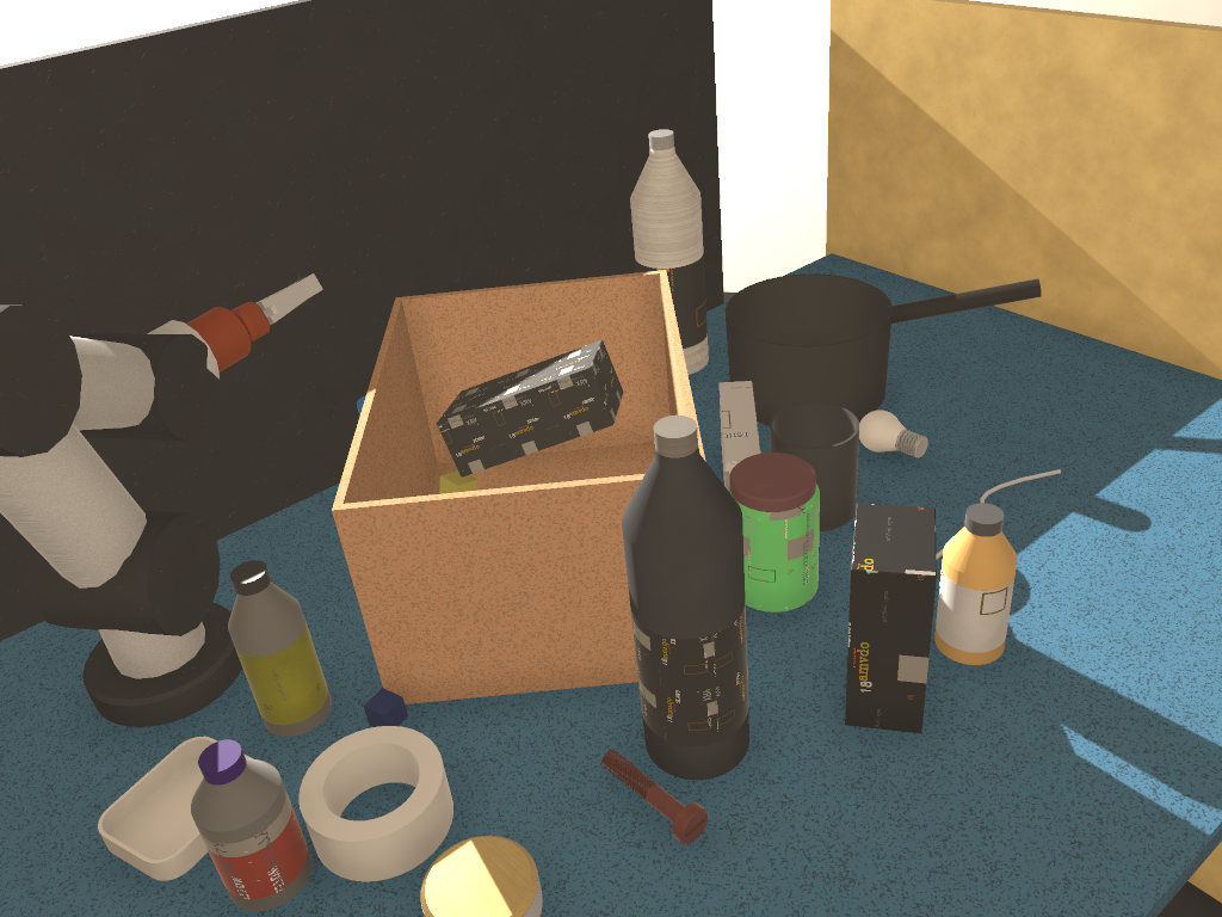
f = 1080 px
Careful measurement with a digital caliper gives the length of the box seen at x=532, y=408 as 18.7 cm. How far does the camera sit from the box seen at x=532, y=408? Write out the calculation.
Actual span = 18.7 cm (from the question)
Opposite edges: (445, 441), (617, 378)
Apparent span = √((617 − 445)² + (441 − 378)²) = 183 px
Distance from the camera = focal length × actual span / apparent span = 1080 × 18.7 / 183 = 110.4 cm
